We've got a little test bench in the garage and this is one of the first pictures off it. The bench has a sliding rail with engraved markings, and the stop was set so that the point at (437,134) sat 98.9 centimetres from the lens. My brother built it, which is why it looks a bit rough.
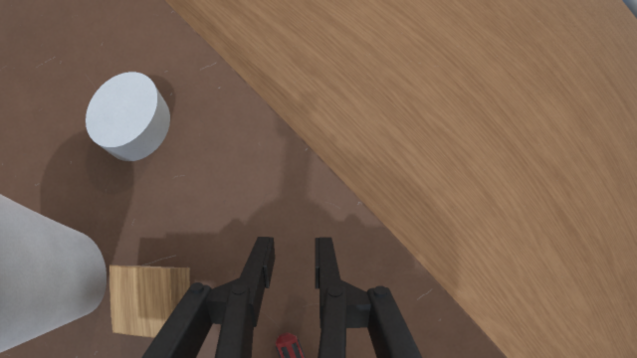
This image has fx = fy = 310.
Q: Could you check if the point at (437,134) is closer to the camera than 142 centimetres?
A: Yes
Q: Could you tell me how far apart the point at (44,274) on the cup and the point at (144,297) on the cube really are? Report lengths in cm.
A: I get 4.7 centimetres.
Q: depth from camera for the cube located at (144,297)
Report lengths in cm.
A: 11.8 centimetres from the camera.
